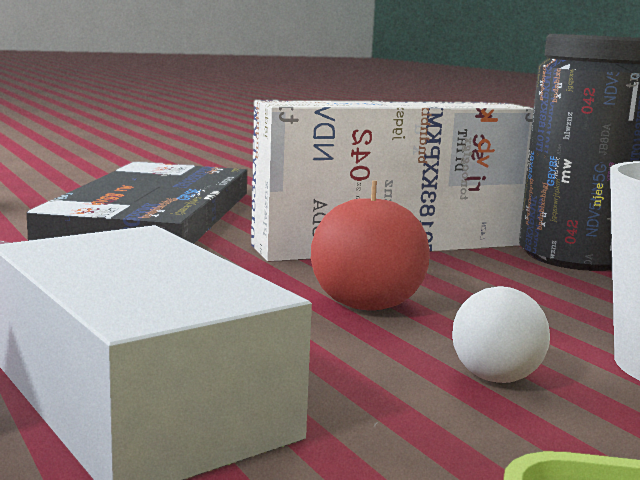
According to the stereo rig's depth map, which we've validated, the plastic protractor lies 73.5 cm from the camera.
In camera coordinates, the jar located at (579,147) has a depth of 48.1 cm.
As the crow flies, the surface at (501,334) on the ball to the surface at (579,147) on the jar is 20.8 cm.
